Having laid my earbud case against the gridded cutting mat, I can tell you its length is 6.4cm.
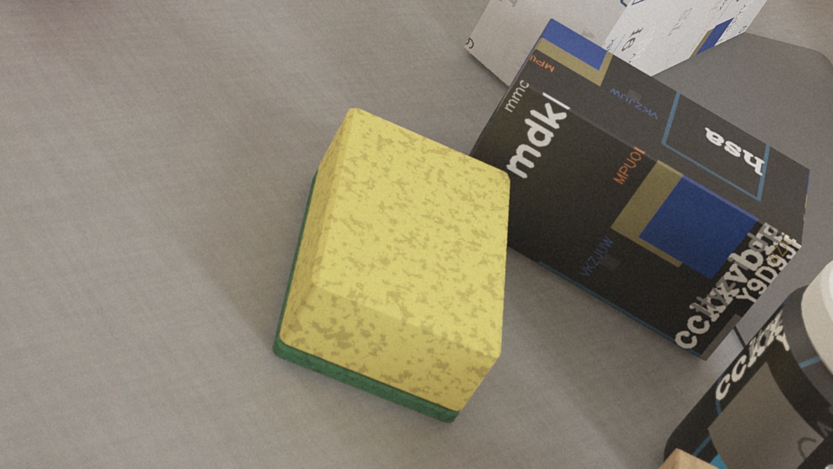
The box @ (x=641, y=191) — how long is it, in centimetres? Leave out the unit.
12.8
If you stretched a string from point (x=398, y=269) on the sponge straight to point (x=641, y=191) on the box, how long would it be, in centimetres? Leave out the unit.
12.1
